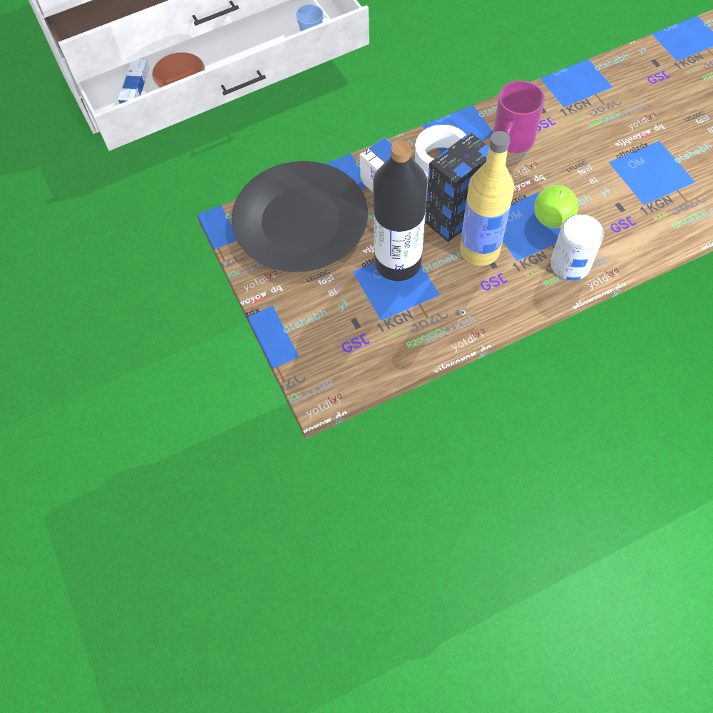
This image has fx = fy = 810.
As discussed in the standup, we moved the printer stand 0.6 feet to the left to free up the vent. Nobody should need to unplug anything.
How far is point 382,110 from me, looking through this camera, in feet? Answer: Approx. 8.5 feet
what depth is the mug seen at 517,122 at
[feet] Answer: Approx. 5.1 feet
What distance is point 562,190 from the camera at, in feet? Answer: Approx. 4.9 feet
